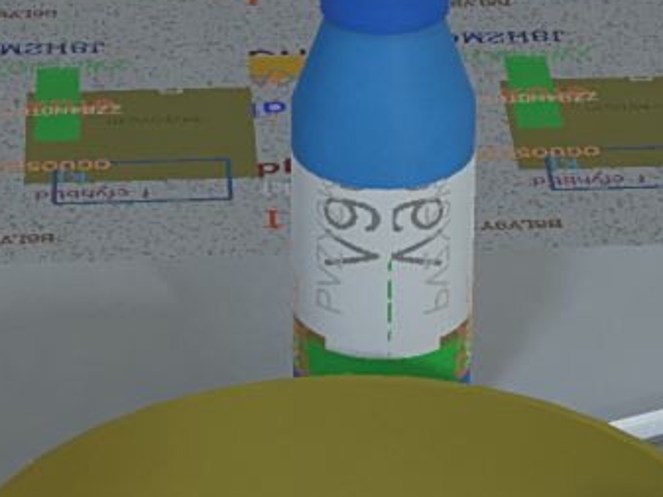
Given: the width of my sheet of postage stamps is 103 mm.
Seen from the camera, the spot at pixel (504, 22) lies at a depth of 2792 mm.
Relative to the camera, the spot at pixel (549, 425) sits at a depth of 803 mm.
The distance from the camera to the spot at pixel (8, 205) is 2542 mm.
